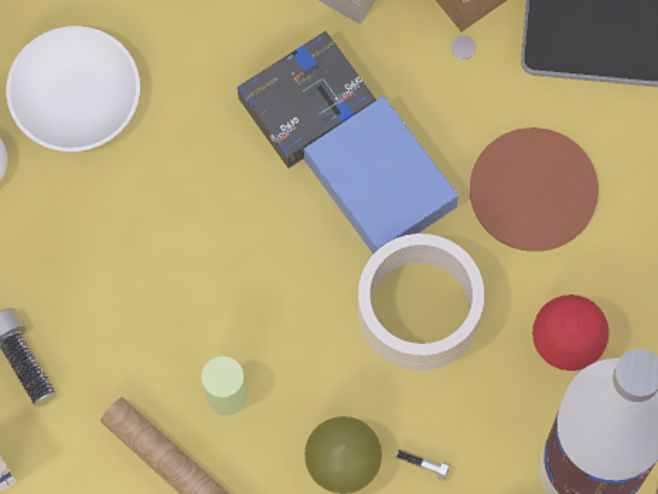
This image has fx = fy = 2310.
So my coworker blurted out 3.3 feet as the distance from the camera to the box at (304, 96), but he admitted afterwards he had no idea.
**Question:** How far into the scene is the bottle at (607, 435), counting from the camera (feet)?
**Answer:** 4.9

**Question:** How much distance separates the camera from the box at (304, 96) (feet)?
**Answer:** 5.8

